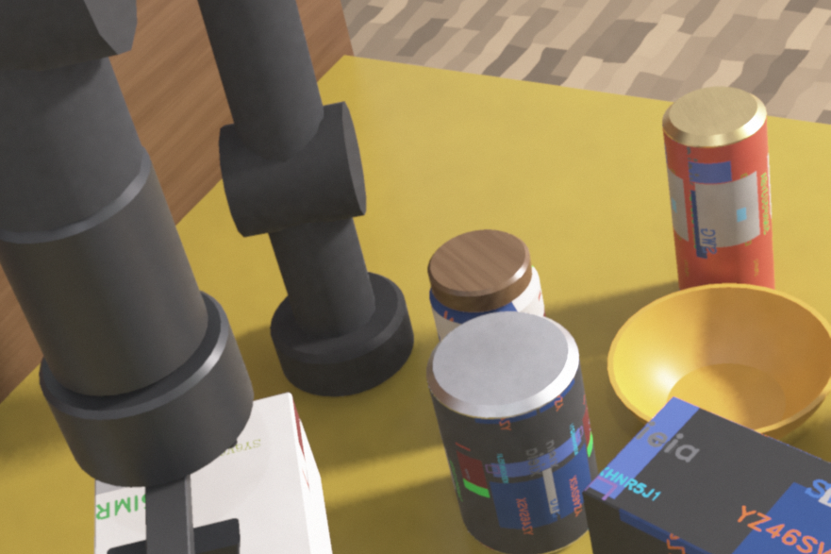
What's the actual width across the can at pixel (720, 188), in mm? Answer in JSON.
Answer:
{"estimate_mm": 52}
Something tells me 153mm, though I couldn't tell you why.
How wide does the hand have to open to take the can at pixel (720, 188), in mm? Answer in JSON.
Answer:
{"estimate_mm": 52}
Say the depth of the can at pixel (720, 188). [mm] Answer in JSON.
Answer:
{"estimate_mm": 786}
